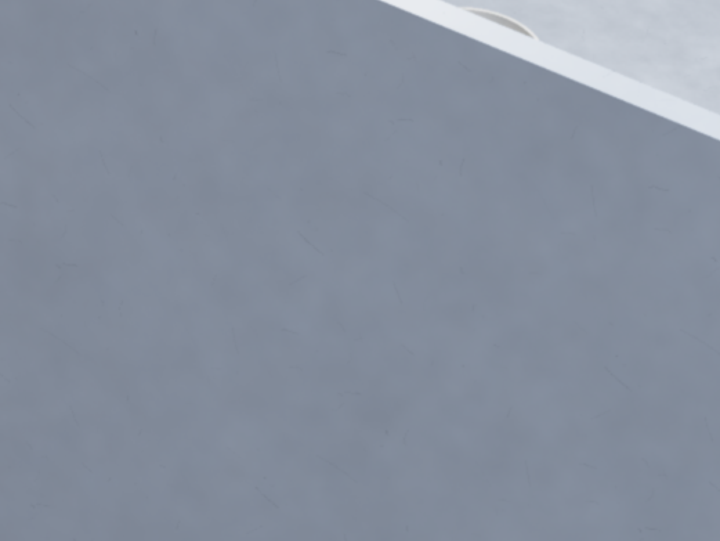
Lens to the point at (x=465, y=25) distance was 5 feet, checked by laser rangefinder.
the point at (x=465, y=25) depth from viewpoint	5 feet
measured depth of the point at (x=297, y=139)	5 feet
